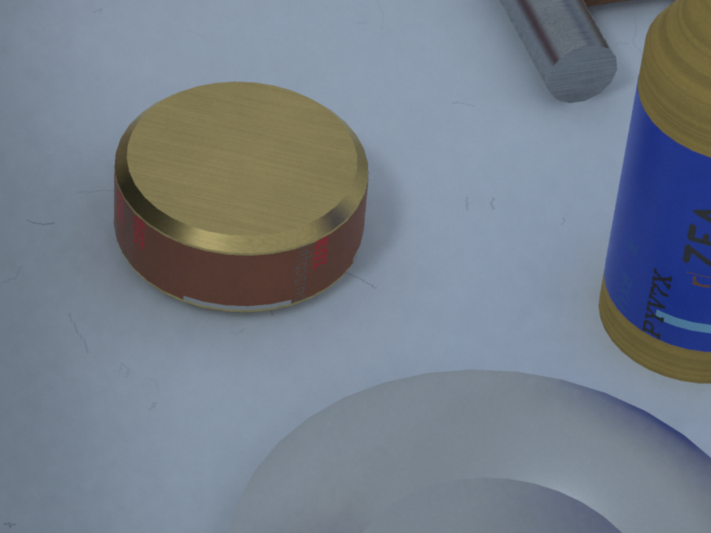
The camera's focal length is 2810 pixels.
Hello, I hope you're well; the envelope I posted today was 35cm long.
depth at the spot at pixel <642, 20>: 106cm.
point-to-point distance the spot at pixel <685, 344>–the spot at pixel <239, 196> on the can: 15cm.
